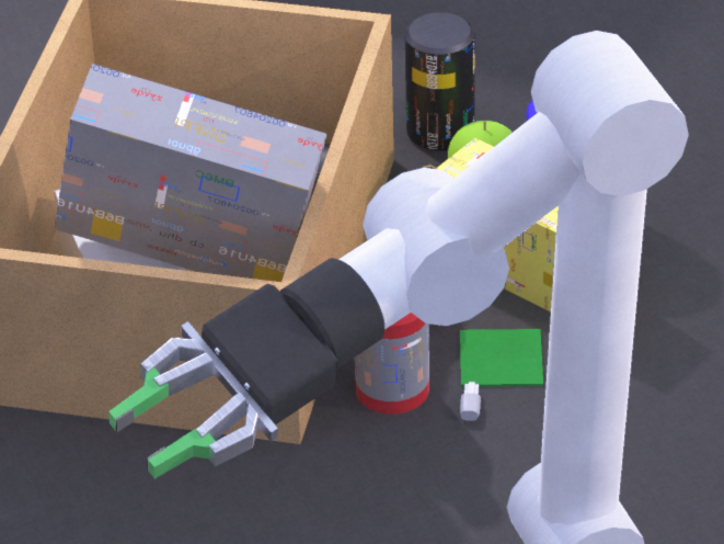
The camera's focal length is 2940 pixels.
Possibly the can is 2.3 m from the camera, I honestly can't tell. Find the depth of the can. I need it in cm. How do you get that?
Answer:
Actual size ≈ 13.4 cm
Endpoints: (439, 12), (439, 150)
Size in the image = 150 − 12 = 138 px
Depth = focal length × actual size / size in the image = 2940 × 13.4 / 138 = 285.5 cm
